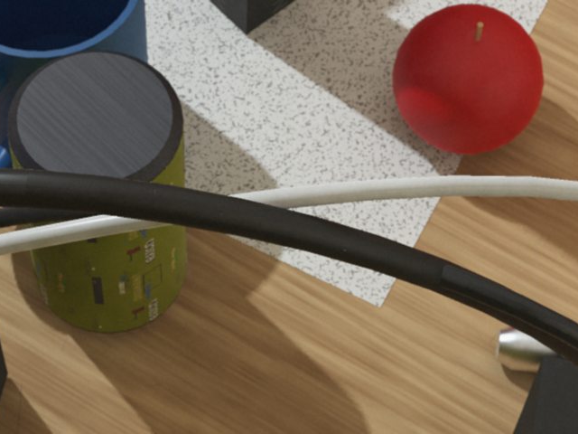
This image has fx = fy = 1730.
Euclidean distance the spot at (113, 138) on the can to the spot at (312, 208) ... 152 millimetres
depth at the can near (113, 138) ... 643 millimetres
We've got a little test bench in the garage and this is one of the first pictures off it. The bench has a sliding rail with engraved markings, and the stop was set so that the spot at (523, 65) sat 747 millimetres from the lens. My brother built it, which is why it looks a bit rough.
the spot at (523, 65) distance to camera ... 747 millimetres
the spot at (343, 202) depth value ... 429 millimetres
